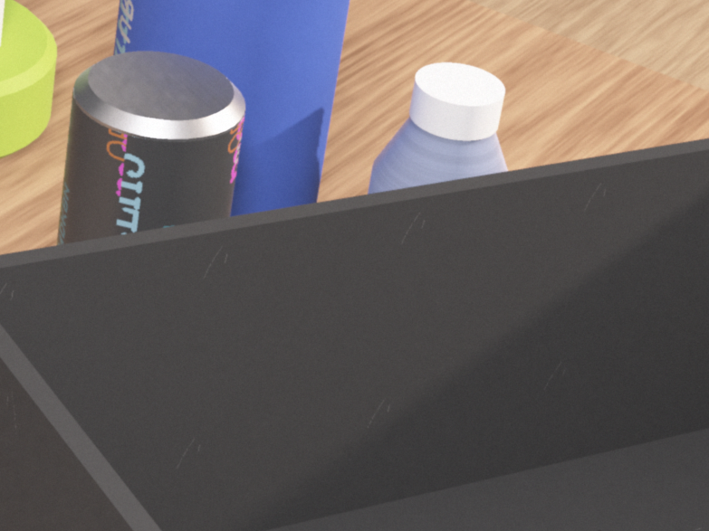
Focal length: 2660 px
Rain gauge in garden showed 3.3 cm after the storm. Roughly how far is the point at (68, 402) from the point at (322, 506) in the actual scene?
11.4 cm or so.

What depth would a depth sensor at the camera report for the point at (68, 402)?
The depth is 77.3 cm.

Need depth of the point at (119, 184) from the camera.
It's roughly 80 cm from the lens.

